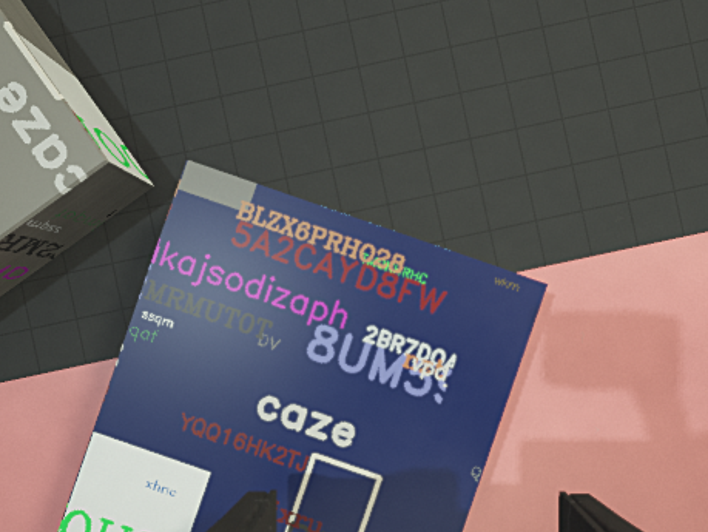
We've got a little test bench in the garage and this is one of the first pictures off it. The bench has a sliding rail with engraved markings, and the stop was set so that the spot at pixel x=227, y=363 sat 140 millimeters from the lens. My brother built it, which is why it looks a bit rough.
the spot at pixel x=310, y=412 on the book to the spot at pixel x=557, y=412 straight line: 99 millimeters
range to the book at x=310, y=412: 136 millimeters
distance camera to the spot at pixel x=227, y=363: 140 millimeters
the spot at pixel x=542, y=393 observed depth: 159 millimeters
